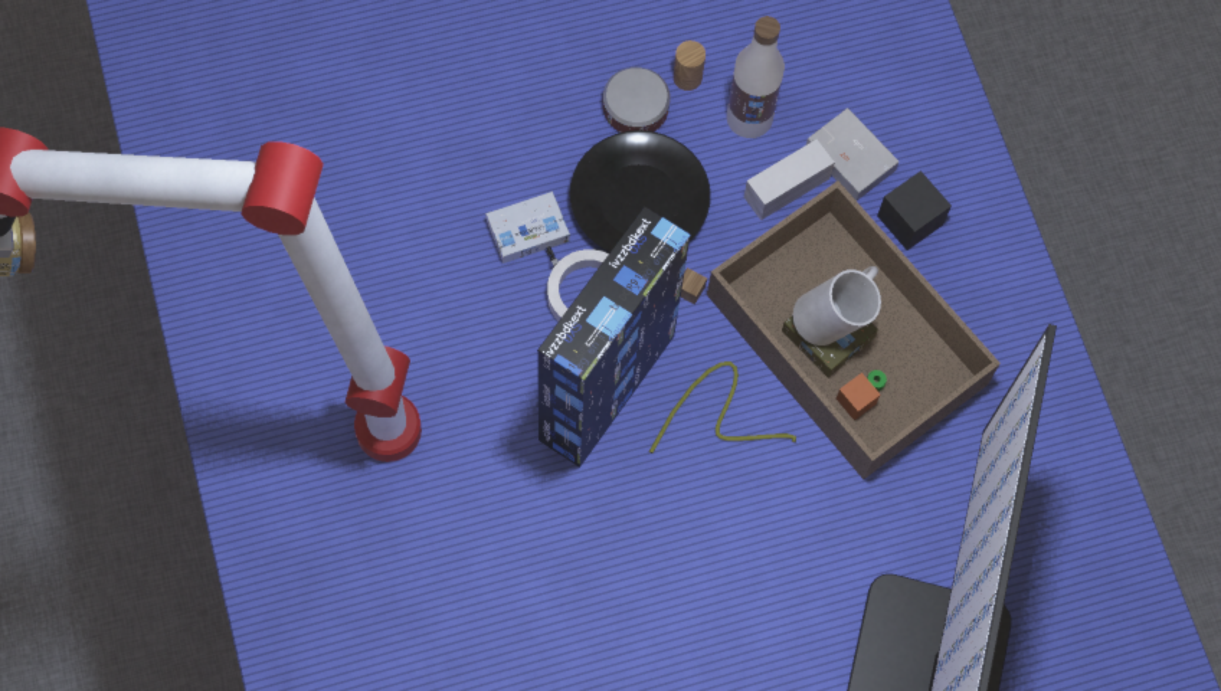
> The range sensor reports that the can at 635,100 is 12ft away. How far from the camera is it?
12ft
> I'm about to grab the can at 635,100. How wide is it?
approximately 0.4ft
